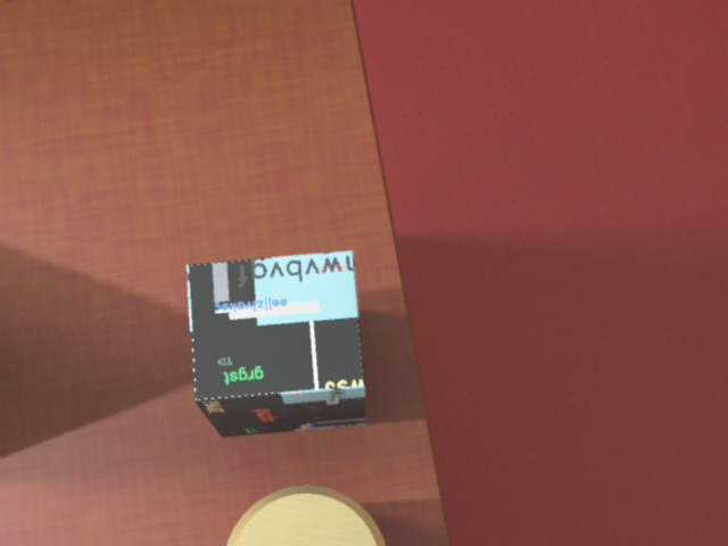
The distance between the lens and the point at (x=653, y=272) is 158 cm.
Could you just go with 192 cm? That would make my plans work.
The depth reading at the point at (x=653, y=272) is 158 cm.
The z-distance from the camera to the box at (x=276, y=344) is 64 cm.
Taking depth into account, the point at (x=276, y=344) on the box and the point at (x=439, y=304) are 94 cm apart.
